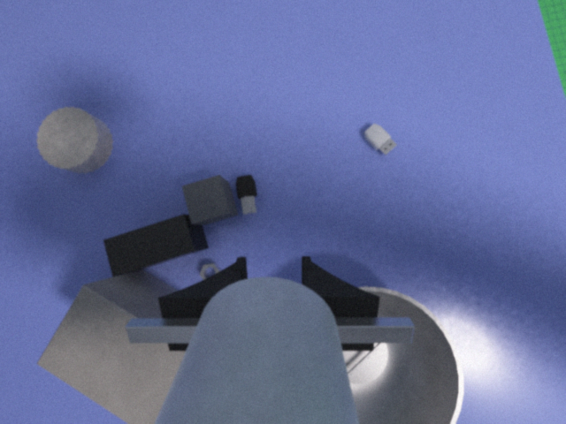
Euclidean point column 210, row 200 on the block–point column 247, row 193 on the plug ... 3.5 centimetres
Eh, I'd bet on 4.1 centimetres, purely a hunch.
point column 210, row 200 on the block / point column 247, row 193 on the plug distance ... 3.5 centimetres
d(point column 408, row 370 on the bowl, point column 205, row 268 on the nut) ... 19.3 centimetres
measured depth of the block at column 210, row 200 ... 21.7 centimetres
